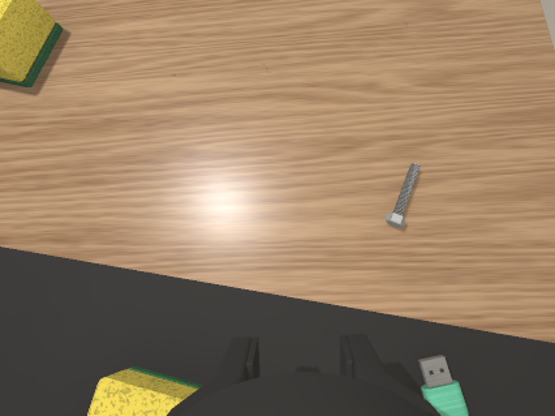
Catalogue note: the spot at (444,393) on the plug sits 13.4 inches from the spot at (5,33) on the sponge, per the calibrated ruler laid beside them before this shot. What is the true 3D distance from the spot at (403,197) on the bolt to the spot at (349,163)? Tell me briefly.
I get 1.5 inches.

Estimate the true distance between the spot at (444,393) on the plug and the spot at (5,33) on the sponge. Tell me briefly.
I'll go with the given 13.4 inches.

